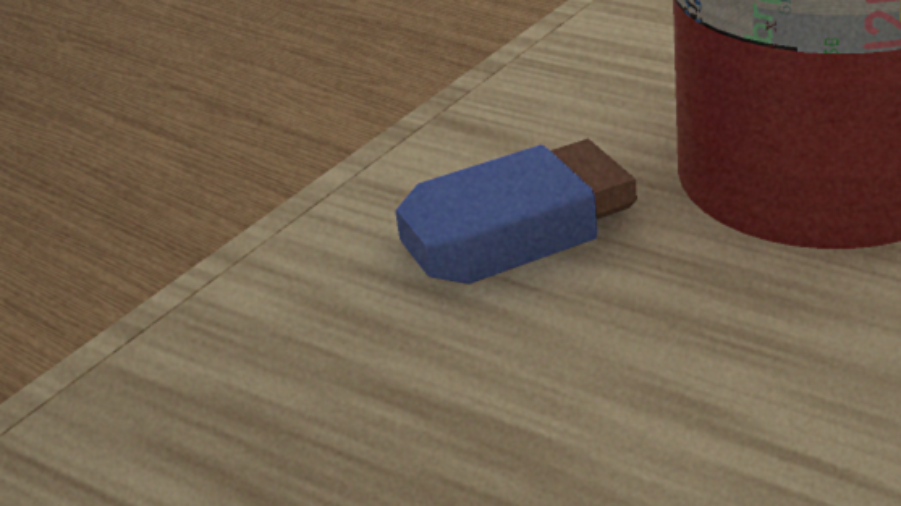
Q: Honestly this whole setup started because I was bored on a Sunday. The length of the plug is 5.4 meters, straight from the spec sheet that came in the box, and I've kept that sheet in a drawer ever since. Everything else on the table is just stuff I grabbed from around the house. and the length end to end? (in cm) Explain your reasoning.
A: 5.4 meters can't be right, so I'll go by the picture.
Depth ≈ 24.3 cm
Endpoints: (405, 245), (629, 174)
Apparent span = √((629 - 405)² + (245 - 174)²) = 235 px
Focal length ≈ 1310 px
True span = depth × apparent span / focal length = 24.3 × 235 / 1310 = 4.4 cm
